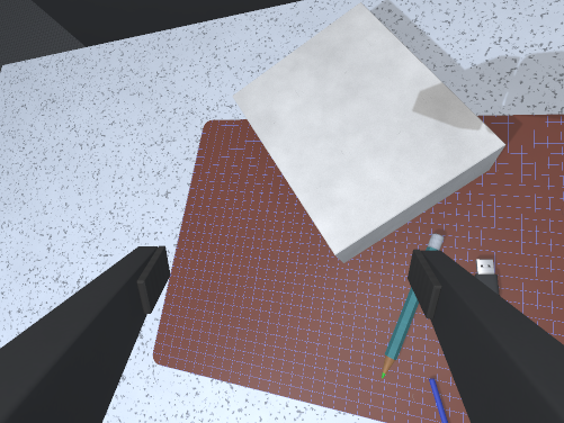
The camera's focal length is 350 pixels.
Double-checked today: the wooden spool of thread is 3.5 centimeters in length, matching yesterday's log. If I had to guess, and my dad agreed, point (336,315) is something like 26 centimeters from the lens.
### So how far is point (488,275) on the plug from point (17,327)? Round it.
51 centimeters or so.

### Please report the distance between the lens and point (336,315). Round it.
32 centimeters.

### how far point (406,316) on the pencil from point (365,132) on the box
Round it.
About 16 centimeters, straight-line.

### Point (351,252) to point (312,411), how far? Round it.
I get 14 centimeters.

